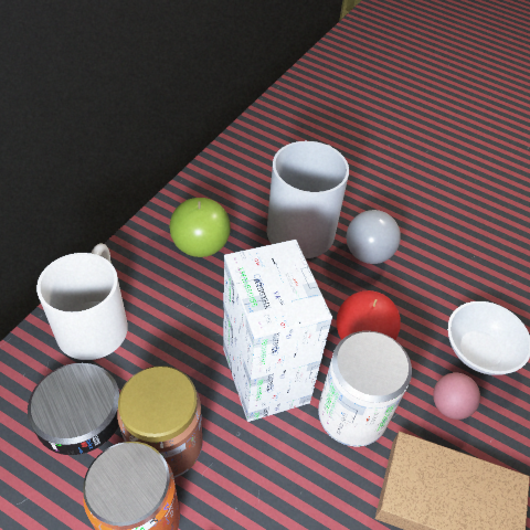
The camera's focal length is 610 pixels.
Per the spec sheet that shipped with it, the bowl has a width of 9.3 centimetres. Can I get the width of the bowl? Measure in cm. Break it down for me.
Physical size = 9.3 cm, as given
So the width is 9.3 cm.
